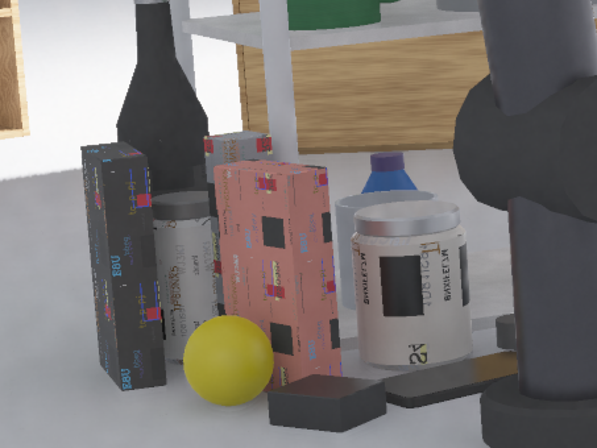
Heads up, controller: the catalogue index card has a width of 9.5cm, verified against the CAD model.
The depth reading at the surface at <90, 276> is 232cm.
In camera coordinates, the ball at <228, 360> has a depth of 172cm.
